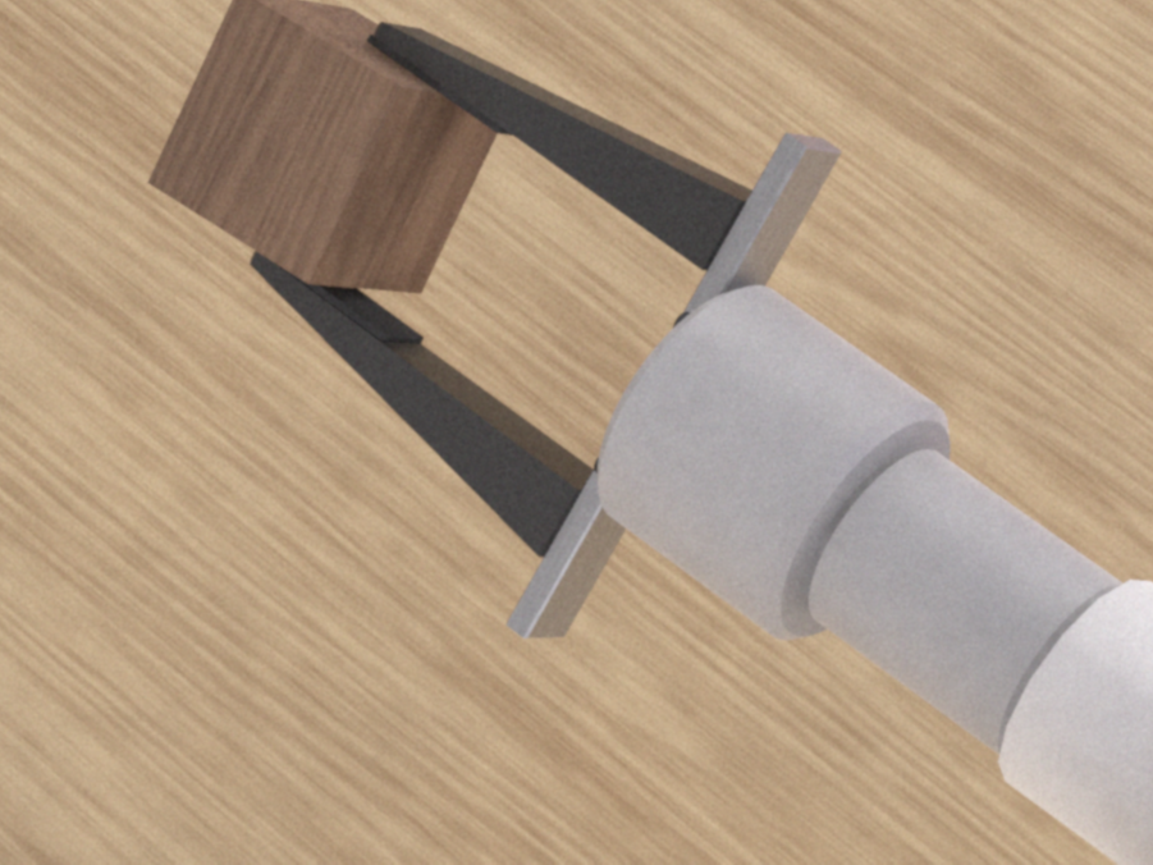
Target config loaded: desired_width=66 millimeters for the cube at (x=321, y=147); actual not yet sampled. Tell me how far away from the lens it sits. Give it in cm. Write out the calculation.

Physical size ≈ 6.5 cm
Opposite edges: (195, 82), (461, 208)
Size in pixels = sqrt((461 - 195)^2 + (208 - 82)^2) = 294 px
Focal length ≈ 5390 px
Depth = focal length * physical size / size in pixels = 5390 * 6.5 / 294 = 119.2 cm
